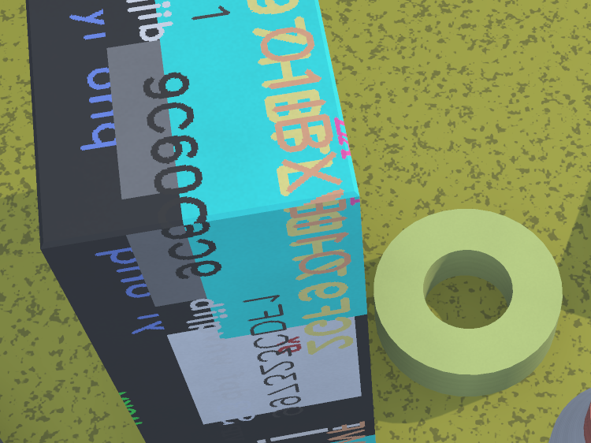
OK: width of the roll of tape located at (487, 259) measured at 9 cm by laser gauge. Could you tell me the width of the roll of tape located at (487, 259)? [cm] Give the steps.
Actual size = 9.0 cm (as stated)
There's nothing to calculate: the width is 9.0 cm.
